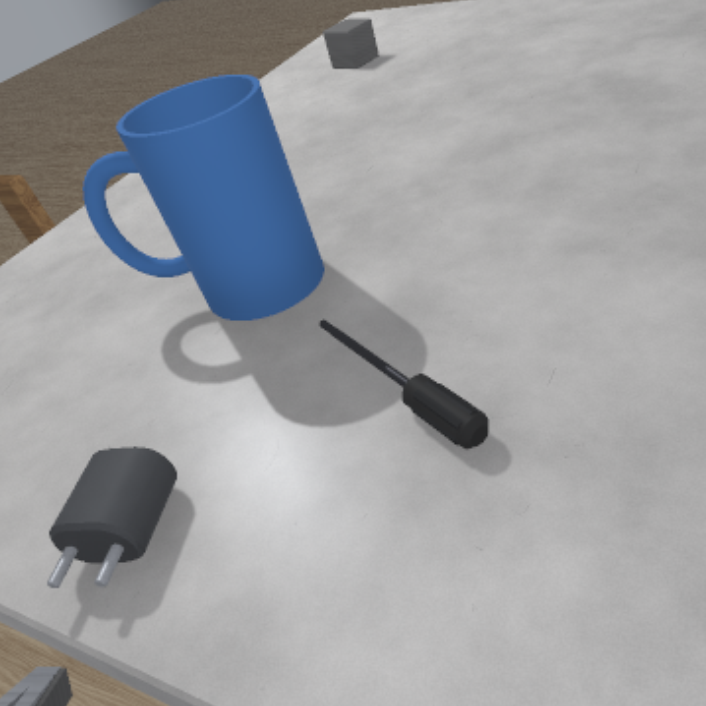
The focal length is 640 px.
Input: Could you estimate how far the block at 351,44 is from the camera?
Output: 627 millimetres
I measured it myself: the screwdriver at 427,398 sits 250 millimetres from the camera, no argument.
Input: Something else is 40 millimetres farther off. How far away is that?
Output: 290 millimetres
